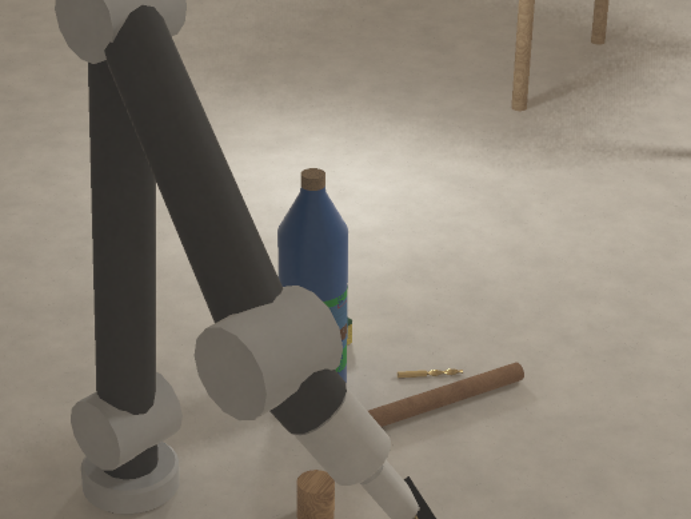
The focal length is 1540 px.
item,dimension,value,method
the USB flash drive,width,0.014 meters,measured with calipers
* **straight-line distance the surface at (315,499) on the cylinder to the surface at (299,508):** 0.03 meters
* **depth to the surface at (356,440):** 1.35 meters
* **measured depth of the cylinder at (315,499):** 1.75 meters
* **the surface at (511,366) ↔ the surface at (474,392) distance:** 0.07 meters
